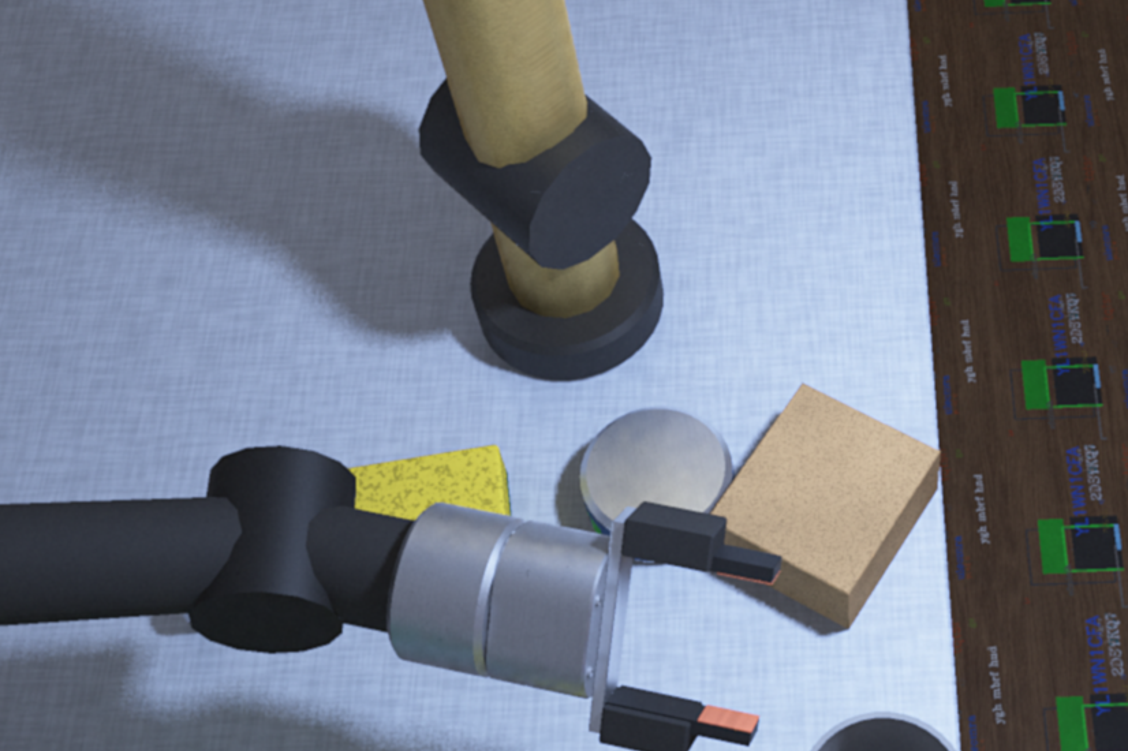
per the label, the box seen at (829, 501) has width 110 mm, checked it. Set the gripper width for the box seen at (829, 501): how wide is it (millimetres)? 110 mm
